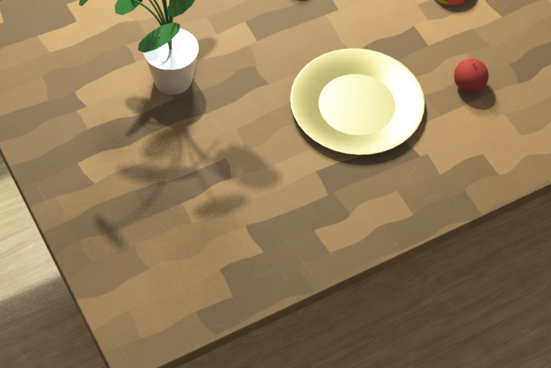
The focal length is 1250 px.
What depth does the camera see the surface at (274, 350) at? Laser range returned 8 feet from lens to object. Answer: 8 feet
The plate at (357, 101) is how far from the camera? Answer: 6.8 feet
